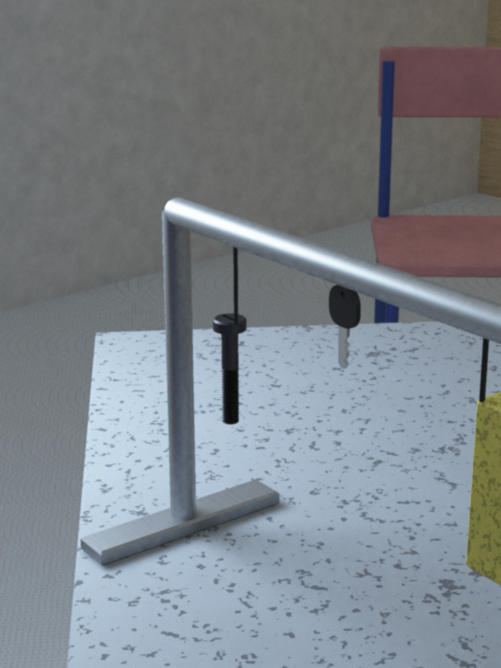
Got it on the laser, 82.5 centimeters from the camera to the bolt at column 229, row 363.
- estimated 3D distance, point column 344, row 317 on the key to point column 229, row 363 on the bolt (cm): 13.1
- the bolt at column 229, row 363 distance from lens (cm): 82.5
